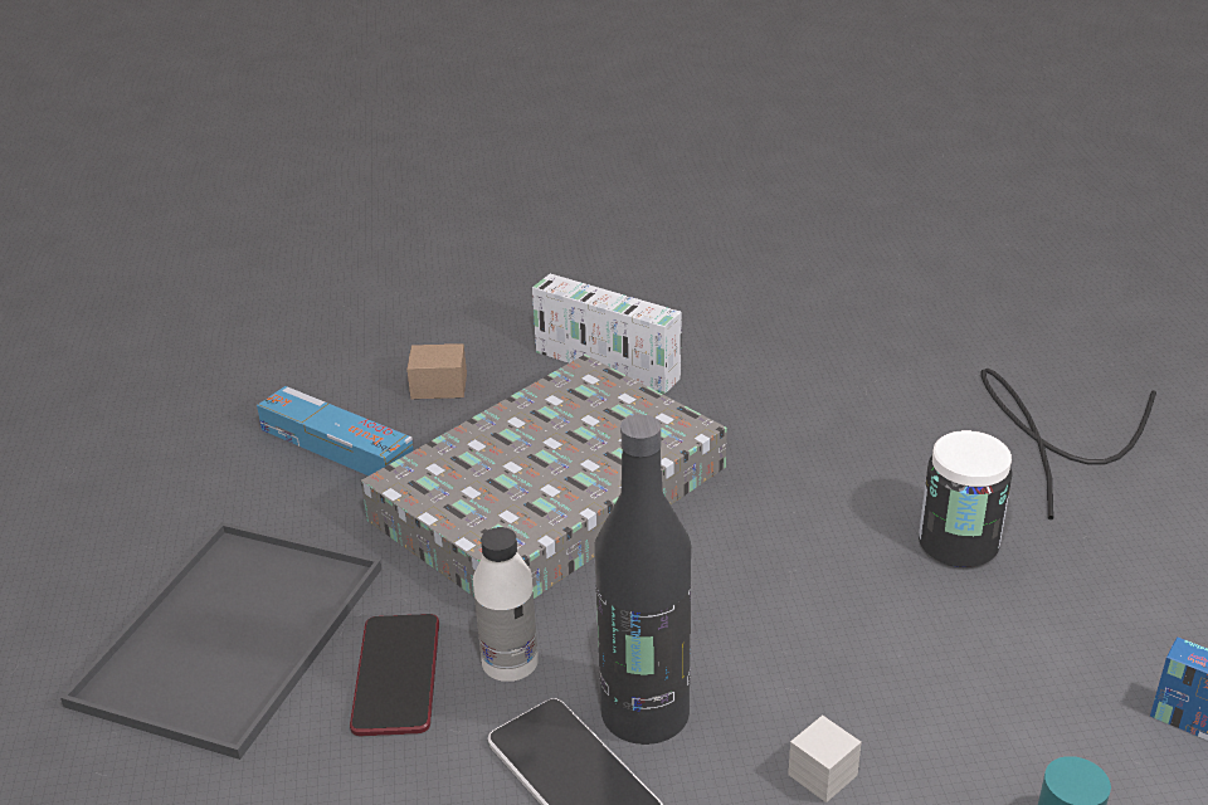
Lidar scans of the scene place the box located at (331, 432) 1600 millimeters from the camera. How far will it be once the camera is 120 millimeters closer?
1480 millimeters

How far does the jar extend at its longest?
139 millimeters

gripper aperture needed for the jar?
80 millimeters

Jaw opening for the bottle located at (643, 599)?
79 millimeters

